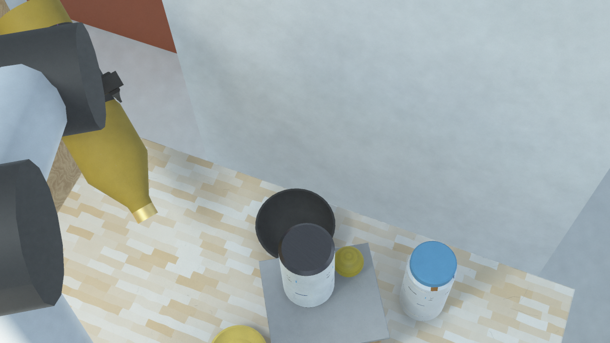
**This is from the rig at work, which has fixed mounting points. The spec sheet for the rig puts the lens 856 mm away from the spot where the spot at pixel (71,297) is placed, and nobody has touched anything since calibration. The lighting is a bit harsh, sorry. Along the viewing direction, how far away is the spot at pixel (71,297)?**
856 mm.

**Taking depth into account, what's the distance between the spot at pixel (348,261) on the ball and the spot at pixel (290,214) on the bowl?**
162 mm.

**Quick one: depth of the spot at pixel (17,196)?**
368 mm.

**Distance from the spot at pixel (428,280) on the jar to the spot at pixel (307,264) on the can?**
129 mm.

